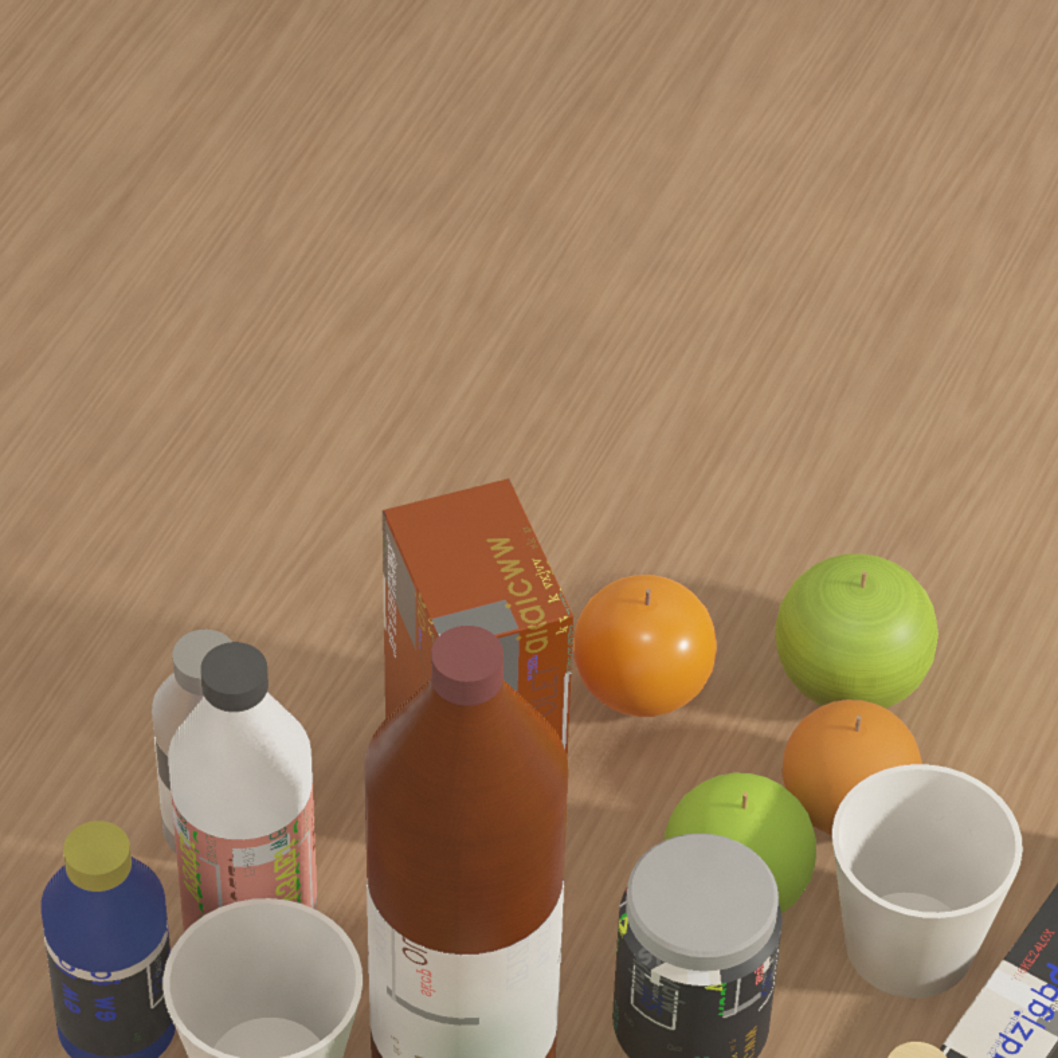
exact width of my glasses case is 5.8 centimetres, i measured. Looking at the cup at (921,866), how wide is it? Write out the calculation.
Distance from the camera ≈ 176.7 cm
Edge pixels: (833, 836), (994, 917)
Size in the image = sqrt((994 - 833)^2 + (917 - 836)^2) = 180 px
Focal length ≈ 3750 px
Real size = distance from the camera * size in the image / focal length = 176.7 * 180 / 3750 = 8.5 cm
